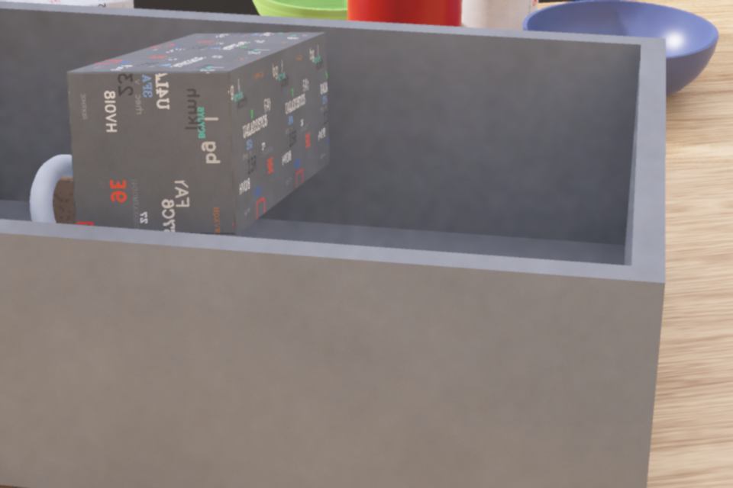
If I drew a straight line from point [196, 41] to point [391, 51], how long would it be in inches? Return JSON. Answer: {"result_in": 5.1}
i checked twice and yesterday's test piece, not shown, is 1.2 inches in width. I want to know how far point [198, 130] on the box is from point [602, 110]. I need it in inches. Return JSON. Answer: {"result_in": 11.8}
